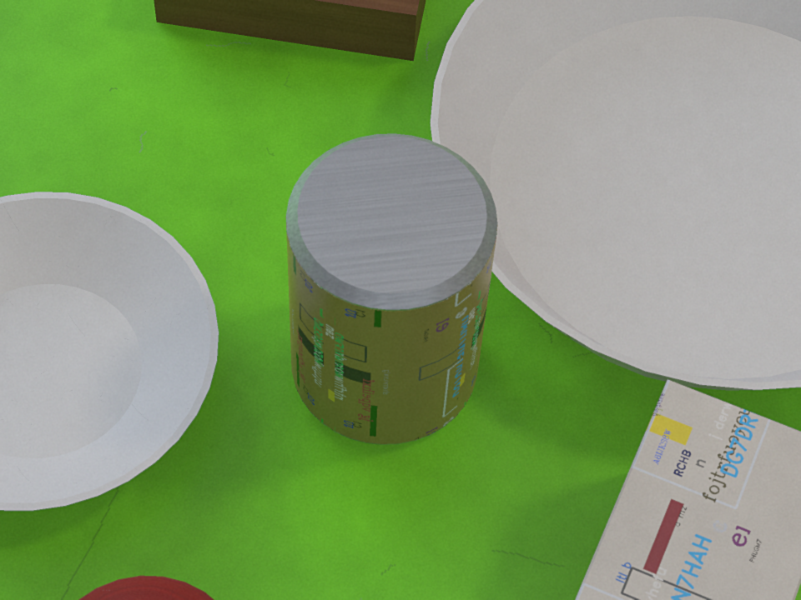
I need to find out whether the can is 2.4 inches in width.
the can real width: 2.8 inches.
